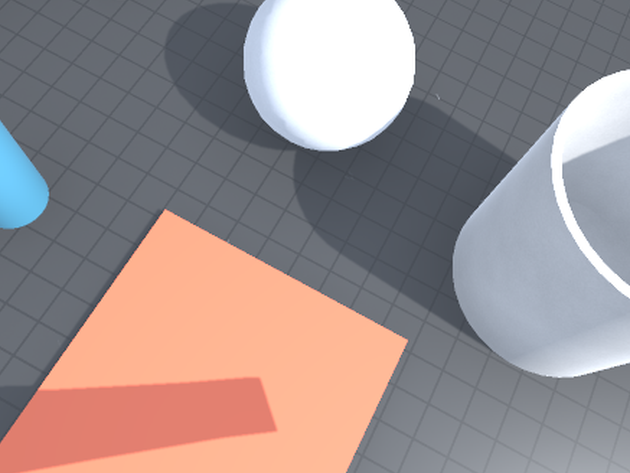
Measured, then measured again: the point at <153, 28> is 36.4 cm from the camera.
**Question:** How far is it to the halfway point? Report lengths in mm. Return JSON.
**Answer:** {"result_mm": 182}

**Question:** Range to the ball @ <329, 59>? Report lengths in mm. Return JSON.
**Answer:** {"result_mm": 267}

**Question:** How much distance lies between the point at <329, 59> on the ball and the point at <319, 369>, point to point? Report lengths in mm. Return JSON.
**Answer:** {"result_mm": 151}

